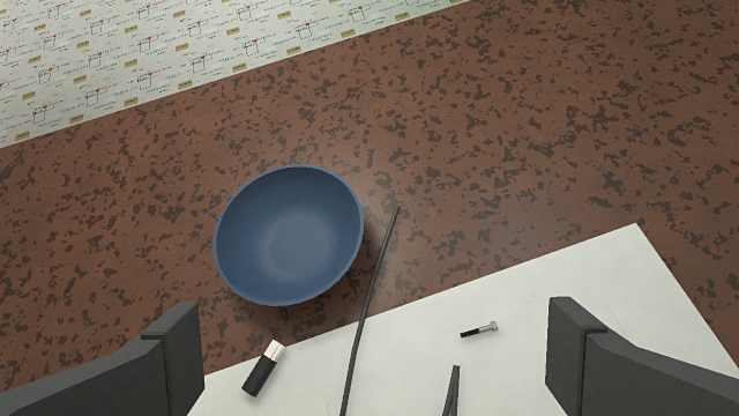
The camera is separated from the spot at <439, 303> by 40cm.
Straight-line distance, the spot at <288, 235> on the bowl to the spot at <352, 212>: 8cm.
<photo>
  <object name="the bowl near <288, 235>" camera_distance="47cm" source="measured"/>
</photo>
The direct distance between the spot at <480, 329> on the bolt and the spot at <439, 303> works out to 4cm.
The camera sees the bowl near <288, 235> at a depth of 47cm.
